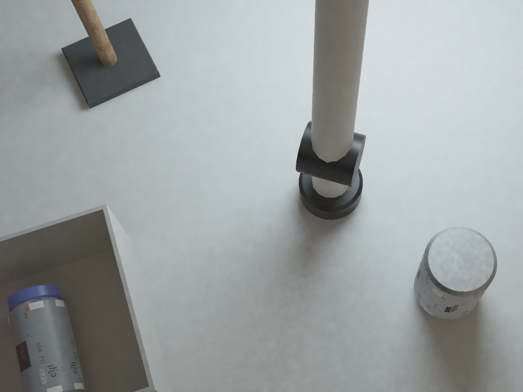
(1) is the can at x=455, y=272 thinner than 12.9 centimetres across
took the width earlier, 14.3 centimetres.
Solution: no
